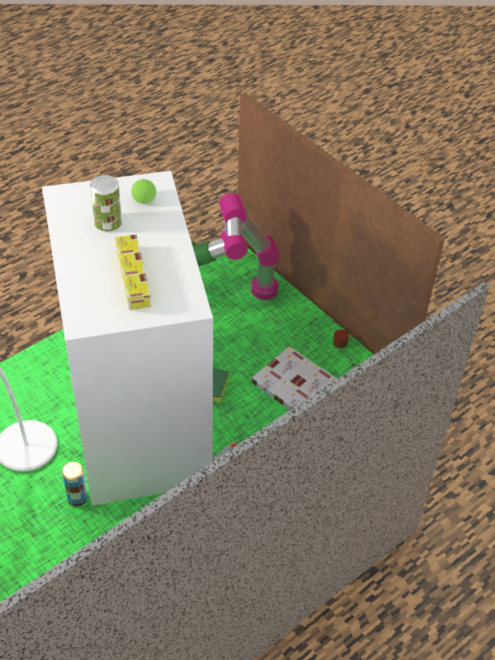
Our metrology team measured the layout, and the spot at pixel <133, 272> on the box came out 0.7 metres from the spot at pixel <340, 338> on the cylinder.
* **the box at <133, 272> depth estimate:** 1.6 metres.
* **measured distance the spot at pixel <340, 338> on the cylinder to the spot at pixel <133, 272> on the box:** 0.7 metres.
